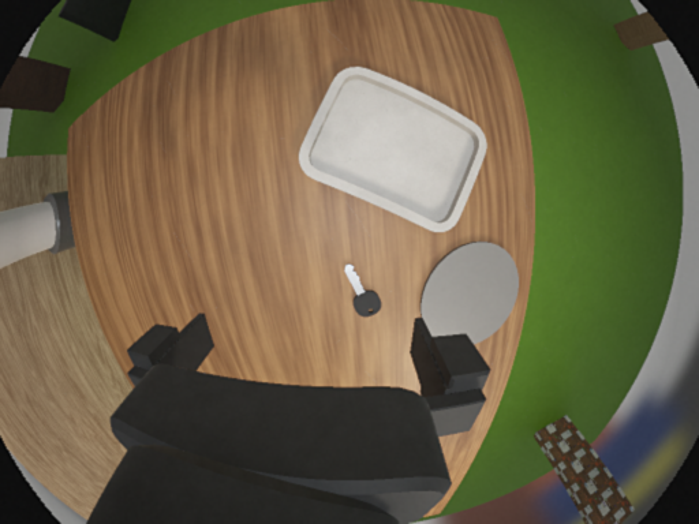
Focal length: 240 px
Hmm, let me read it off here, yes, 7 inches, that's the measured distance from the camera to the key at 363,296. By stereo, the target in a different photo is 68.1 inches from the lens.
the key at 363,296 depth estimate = 7 inches
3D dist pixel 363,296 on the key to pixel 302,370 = 3.6 inches
